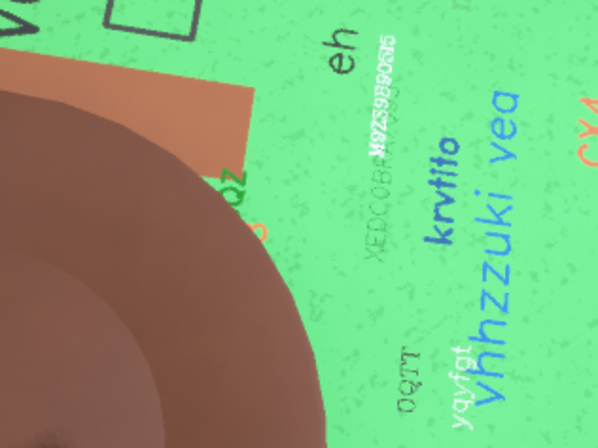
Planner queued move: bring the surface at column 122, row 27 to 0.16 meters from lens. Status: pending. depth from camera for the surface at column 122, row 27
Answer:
0.317 meters
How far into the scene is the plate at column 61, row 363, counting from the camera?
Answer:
0.274 meters
